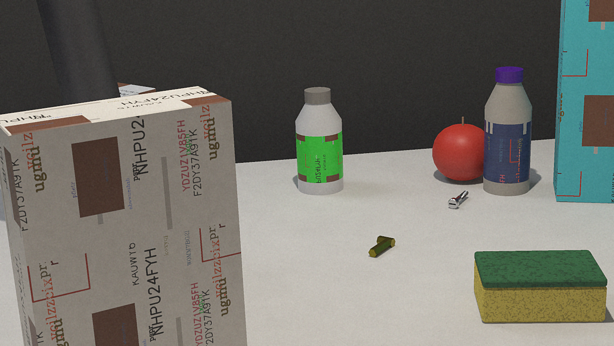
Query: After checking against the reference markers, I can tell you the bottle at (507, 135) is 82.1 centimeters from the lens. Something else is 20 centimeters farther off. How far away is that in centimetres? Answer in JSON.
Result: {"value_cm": 102.1}
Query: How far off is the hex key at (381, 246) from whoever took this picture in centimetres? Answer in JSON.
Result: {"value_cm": 71.9}
